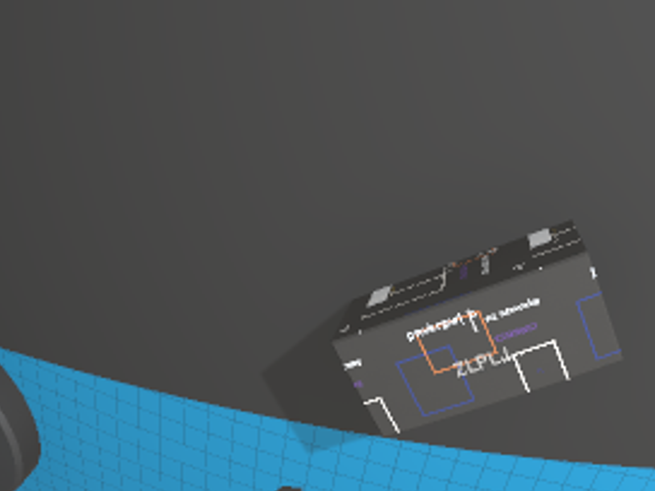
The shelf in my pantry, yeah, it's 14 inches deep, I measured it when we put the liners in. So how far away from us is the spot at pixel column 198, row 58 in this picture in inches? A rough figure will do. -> approximately 8 inches
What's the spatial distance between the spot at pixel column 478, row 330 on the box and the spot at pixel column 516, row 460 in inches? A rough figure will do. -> approximately 3 inches
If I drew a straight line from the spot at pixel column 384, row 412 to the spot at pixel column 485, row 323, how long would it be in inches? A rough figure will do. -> approximately 2 inches
